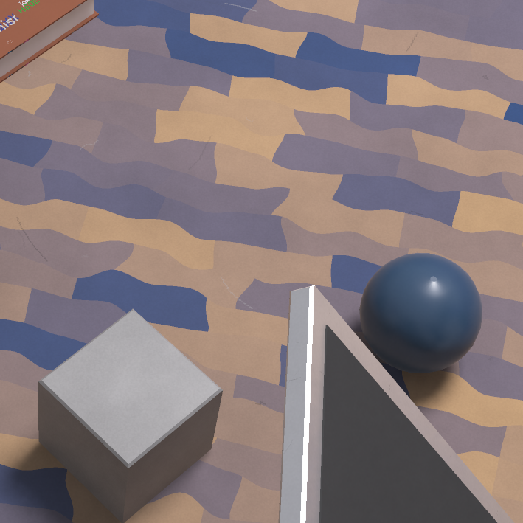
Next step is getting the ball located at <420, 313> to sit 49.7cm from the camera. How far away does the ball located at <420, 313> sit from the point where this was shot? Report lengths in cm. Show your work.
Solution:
Actual size ≈ 4.9 cm
Opposite edges: (360, 313), (482, 313)
Apparent size = 482 − 360 = 122 px
Focal length ≈ 1500 px
Distance = focal length × actual size ÷ apparent size = 1500 × 4.9 ÷ 122 = 60.2 cm
